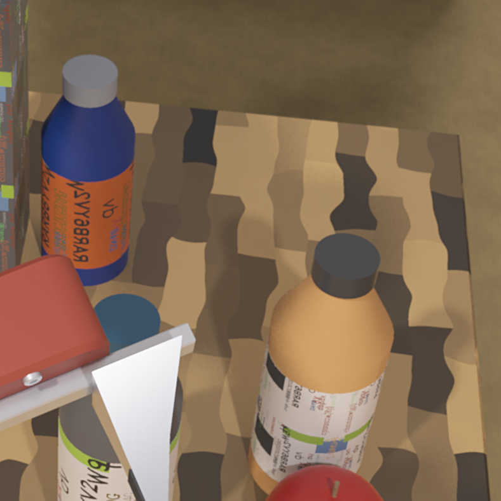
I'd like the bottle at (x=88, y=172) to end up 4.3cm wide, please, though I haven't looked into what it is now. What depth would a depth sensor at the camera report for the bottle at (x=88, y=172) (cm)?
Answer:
77.7cm
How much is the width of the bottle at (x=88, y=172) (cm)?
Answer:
5.2cm
